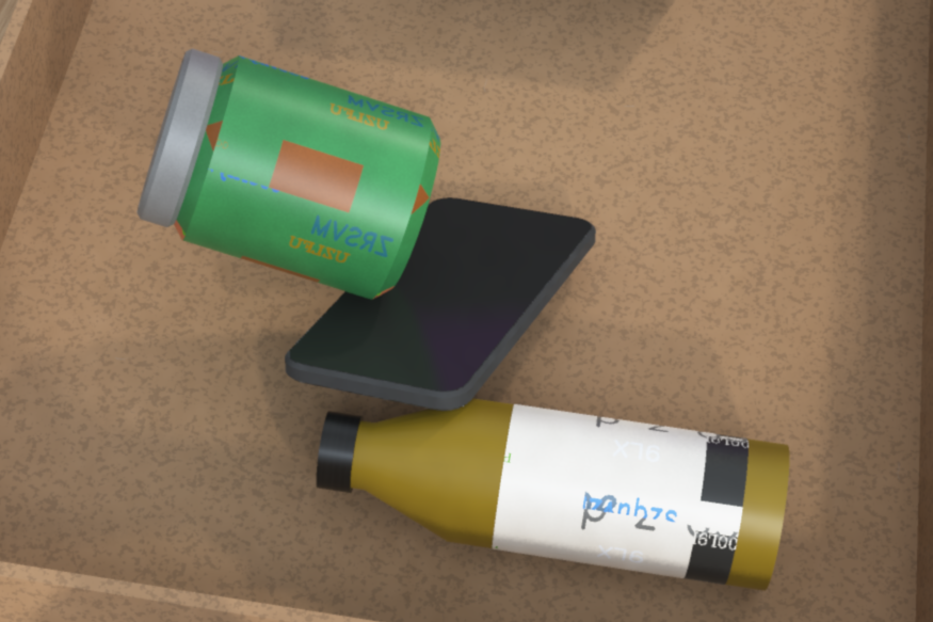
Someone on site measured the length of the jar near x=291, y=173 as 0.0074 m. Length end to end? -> It looks closer to 0.104 m, so I'd double-check that 0.0074 m.
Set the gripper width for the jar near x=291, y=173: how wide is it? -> 0.073 m
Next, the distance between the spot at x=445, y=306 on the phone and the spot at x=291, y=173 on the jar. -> They're about 0.089 m apart.
